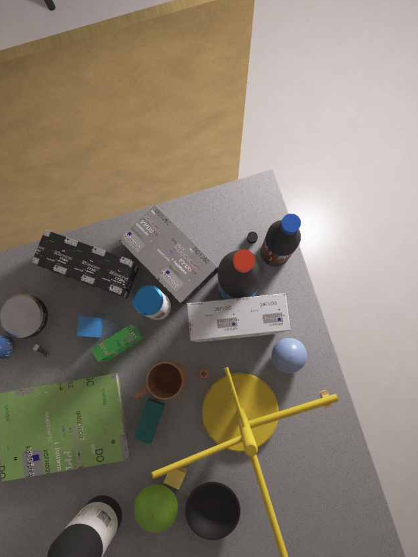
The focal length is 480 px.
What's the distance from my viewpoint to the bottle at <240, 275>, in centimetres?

71.4 cm

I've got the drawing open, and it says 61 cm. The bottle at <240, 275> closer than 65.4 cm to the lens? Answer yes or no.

yes

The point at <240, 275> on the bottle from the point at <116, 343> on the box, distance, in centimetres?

25.8 cm

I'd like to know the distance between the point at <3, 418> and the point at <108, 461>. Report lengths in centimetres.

18.3 cm

